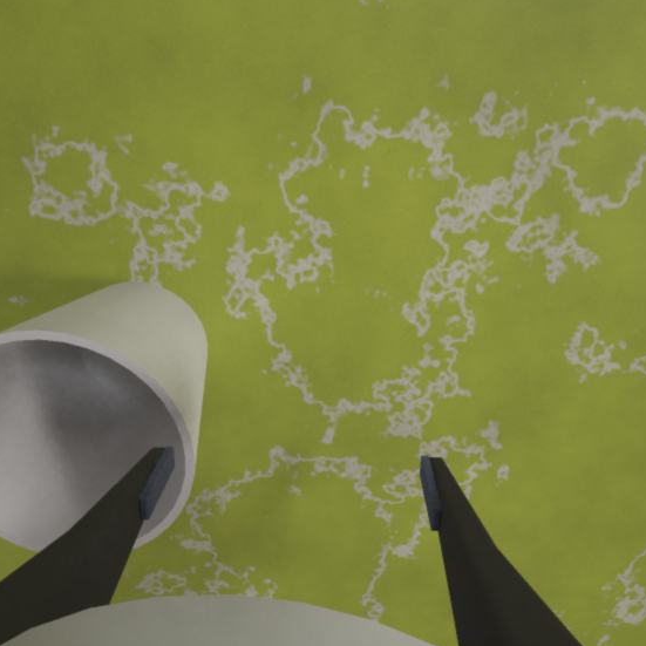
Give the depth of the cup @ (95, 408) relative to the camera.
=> about 10.2 inches
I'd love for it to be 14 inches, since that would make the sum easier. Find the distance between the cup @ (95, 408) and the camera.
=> about 10.2 inches
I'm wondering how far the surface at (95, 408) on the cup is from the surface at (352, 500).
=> about 5.3 inches
